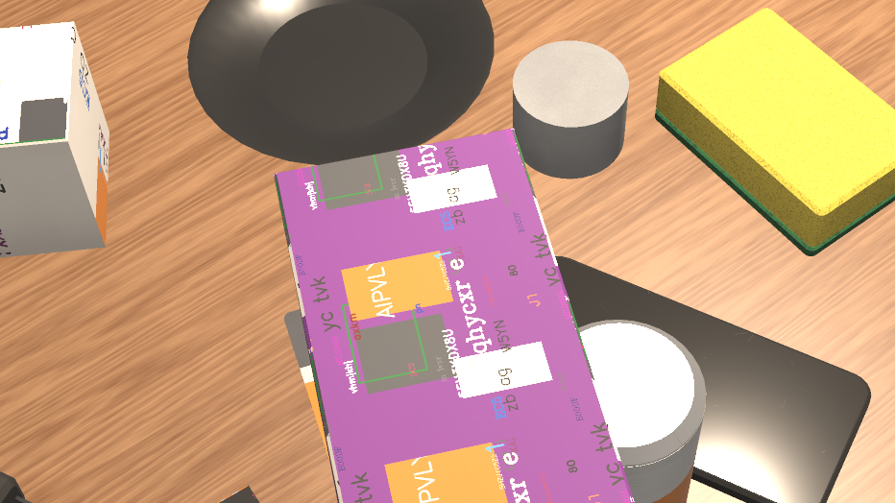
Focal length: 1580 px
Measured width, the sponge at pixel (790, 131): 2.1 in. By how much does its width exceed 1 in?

That comes to 1.1 in.

